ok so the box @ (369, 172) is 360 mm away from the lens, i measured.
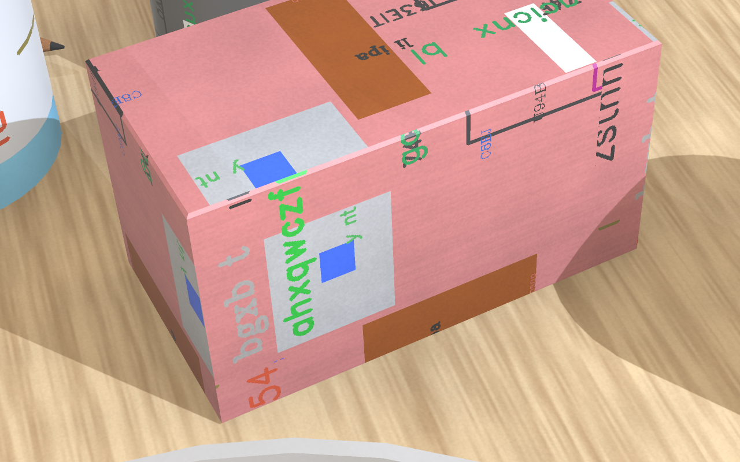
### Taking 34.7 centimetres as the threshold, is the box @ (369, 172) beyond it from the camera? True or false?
True

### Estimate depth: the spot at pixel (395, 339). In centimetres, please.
40.6 centimetres

